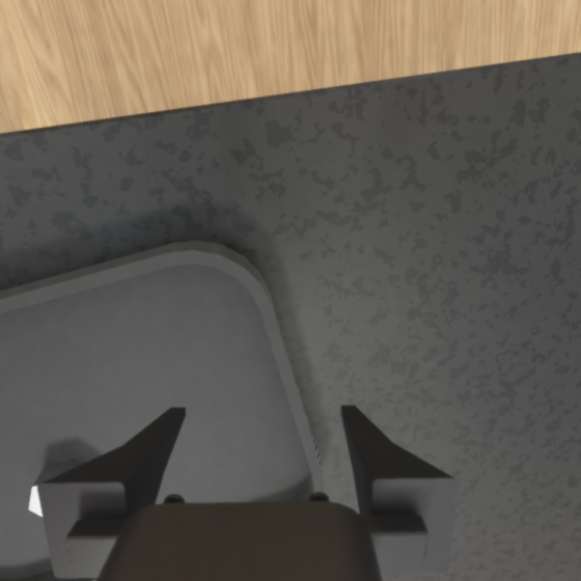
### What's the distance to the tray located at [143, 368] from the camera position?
0.226 meters.

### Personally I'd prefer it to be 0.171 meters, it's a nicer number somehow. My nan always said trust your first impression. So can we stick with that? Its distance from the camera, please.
0.226 meters.

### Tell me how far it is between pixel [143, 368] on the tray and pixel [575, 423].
0.307 meters.

